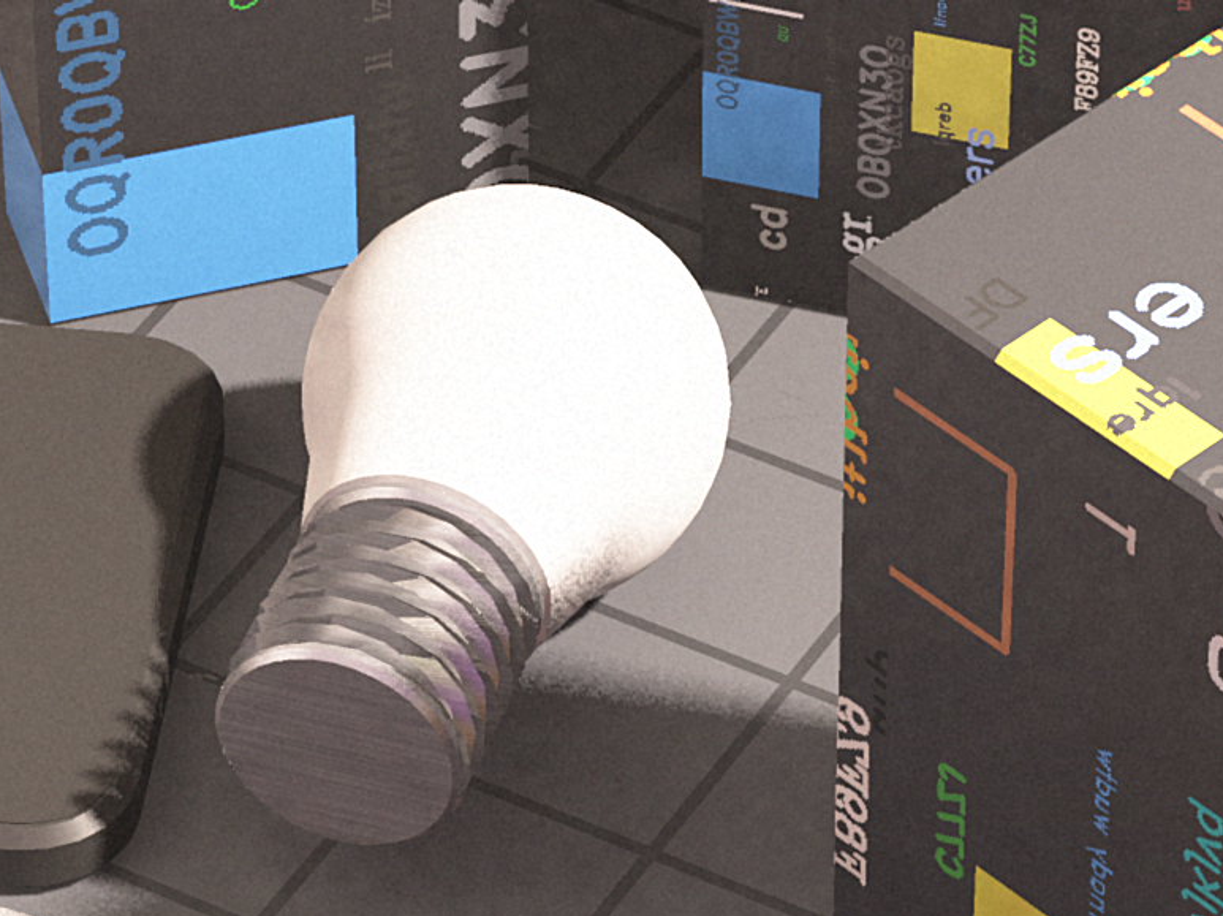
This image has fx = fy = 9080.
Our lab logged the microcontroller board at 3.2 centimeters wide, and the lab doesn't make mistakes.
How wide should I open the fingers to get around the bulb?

approximately 3.6 centimeters

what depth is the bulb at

approximately 87.5 centimeters

